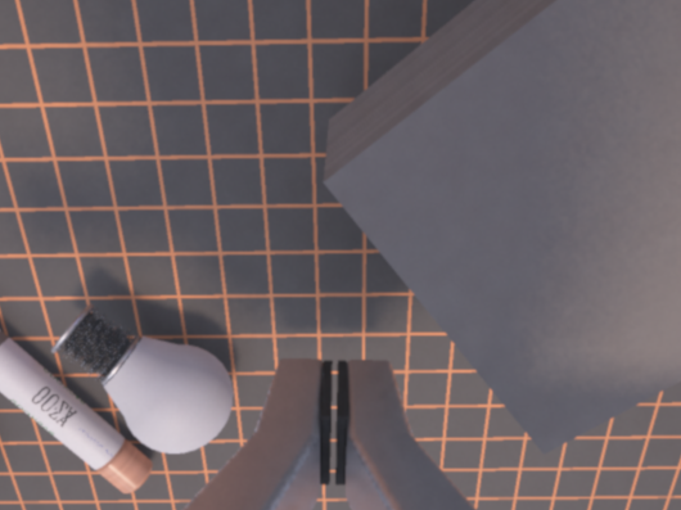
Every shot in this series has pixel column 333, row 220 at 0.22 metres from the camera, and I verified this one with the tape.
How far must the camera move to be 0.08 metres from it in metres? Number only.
0.14
